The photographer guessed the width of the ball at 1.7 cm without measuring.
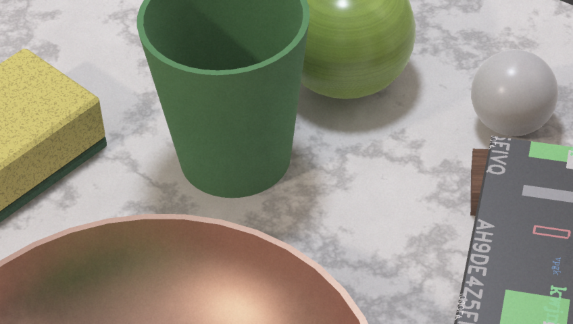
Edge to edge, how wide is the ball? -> 4.2 cm
